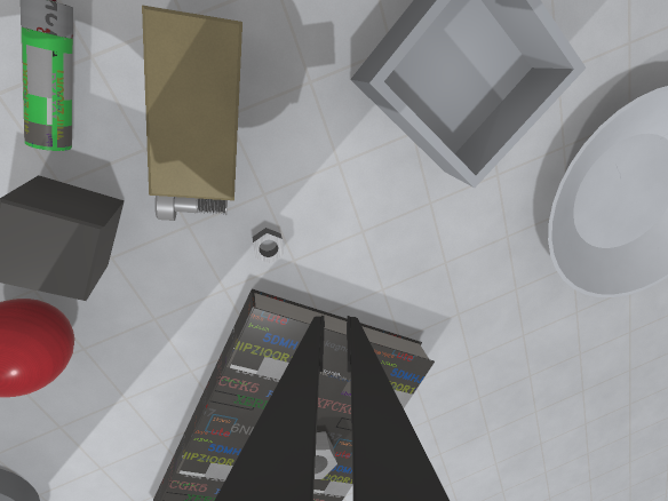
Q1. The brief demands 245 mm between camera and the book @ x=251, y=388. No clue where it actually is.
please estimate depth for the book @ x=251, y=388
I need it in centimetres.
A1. 29.7 cm.

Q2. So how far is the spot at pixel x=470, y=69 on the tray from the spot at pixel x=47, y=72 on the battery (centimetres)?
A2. 23.4 cm.

